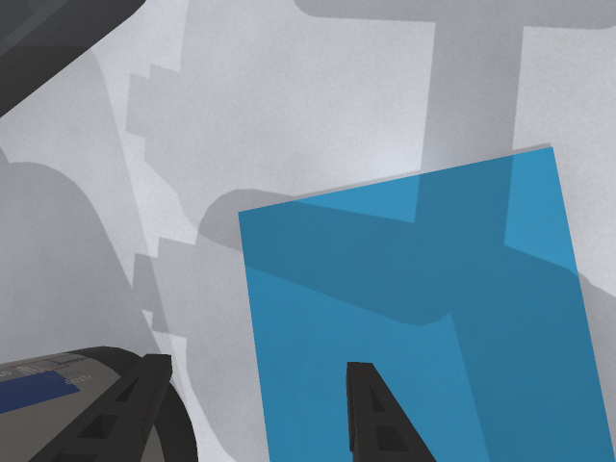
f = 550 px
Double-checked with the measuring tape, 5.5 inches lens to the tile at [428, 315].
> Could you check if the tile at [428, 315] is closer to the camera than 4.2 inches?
no
